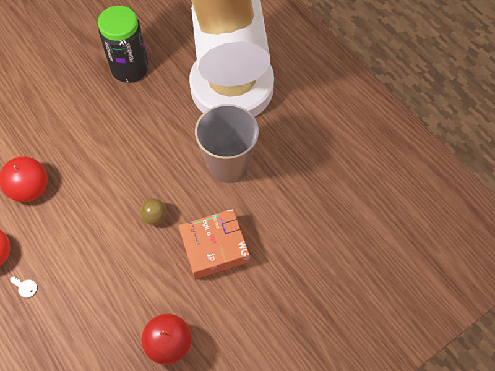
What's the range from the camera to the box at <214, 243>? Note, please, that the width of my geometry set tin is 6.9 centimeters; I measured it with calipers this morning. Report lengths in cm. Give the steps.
Physical size ≈ 8.4 cm
Edges: (186, 252), (242, 235)
Size in the image = √((242 − 186)² + (252 − 235)²) = 59 px
Focal length ≈ 660 px
Depth = focal length × physical size ÷ size in the image = 660 × 8.4 ÷ 59 = 94.0 cm
